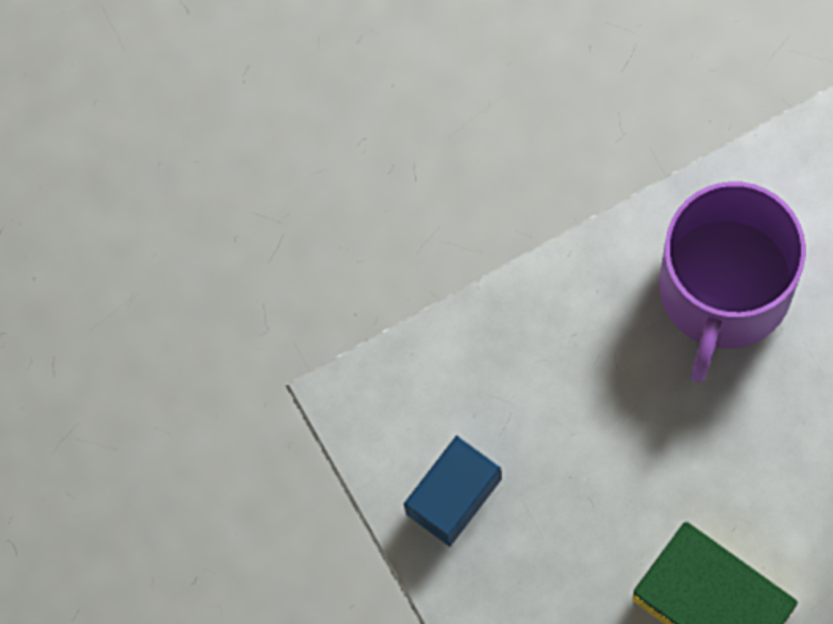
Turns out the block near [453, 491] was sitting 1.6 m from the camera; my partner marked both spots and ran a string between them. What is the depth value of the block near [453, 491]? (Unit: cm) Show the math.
Depth: about 160.0 cm (from the question)
So the depth is 160.0 cm.
